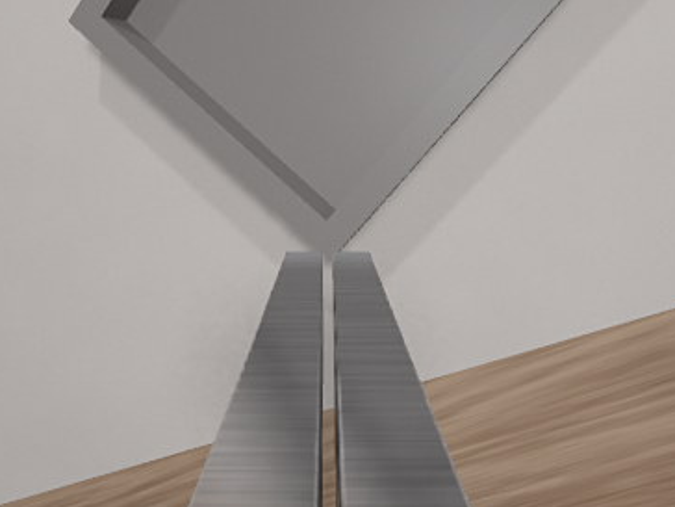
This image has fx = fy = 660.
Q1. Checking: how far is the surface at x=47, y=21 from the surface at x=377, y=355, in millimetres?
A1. 190 mm

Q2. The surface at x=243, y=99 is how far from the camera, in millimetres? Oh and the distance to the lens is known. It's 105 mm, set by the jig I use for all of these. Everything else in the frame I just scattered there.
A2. 105 mm

